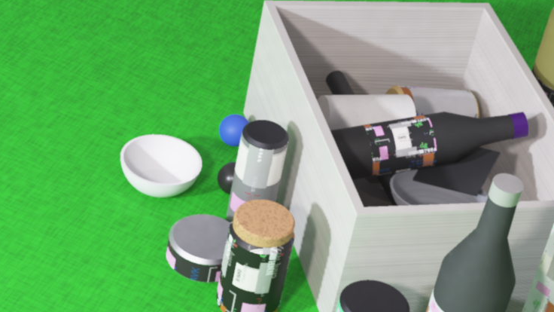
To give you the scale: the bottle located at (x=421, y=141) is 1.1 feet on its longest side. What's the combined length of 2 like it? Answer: 2.2 feet
